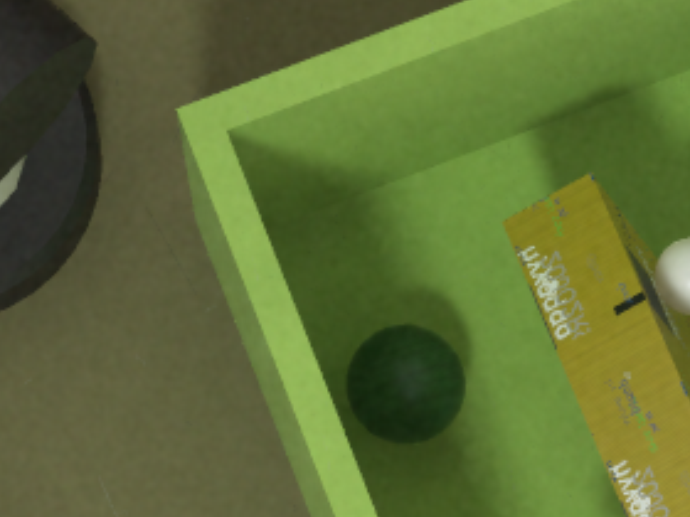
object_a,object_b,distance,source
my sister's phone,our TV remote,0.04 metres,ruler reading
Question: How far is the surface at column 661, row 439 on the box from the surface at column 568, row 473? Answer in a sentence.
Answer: Going straight from the surface at column 661, row 439 on the box to the surface at column 568, row 473 covers 0.14 metres.

